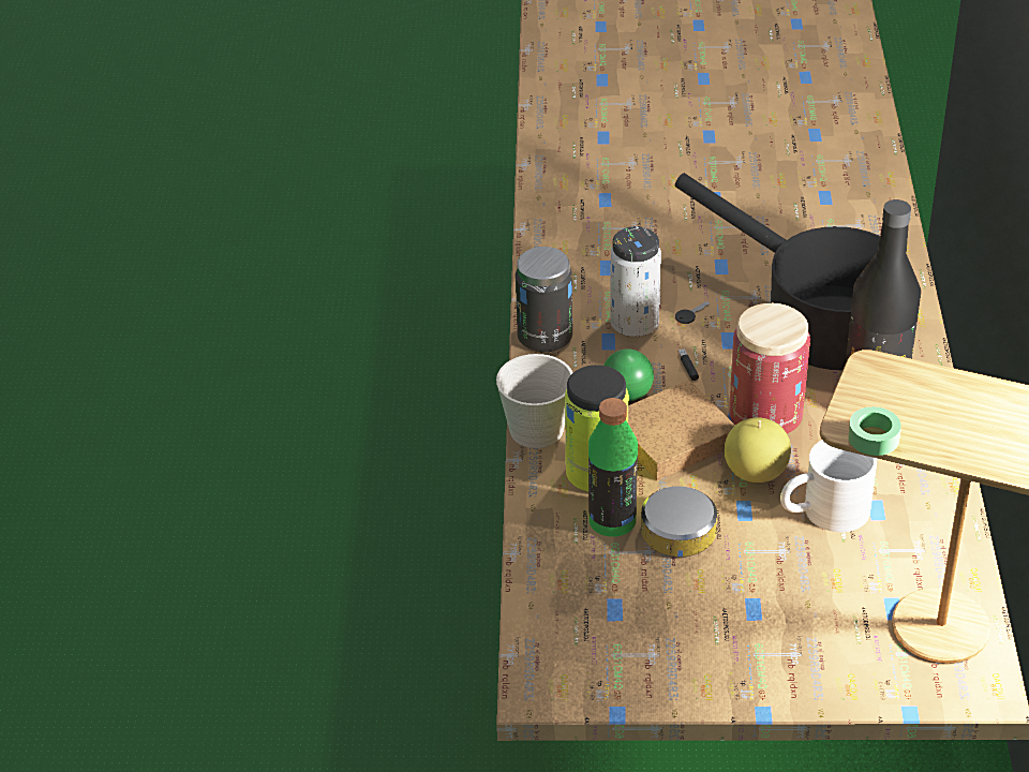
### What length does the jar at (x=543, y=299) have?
around 0.13 m

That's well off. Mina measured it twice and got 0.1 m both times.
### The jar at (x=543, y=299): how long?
It's 0.1 m long.

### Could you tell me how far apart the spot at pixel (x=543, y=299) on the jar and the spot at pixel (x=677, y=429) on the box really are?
I get 0.18 m.

